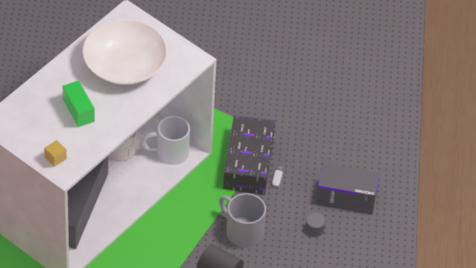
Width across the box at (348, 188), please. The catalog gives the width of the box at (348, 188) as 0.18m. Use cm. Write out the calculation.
True span = 18.0 cm (from the question)
Answer: 18.0 cm
